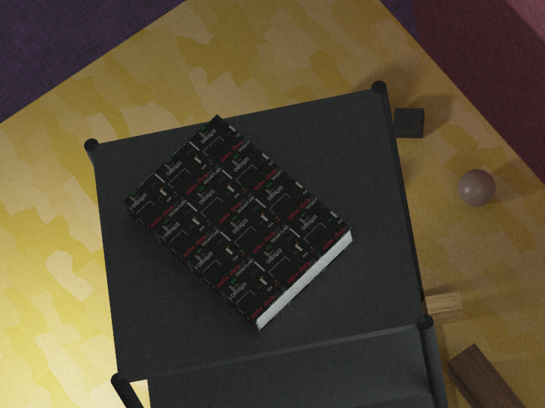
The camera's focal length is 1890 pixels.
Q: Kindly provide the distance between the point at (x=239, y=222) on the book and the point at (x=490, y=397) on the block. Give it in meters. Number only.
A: 0.64
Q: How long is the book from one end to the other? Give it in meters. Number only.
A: 0.22
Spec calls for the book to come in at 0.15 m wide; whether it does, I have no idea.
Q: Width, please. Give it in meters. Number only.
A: 0.16
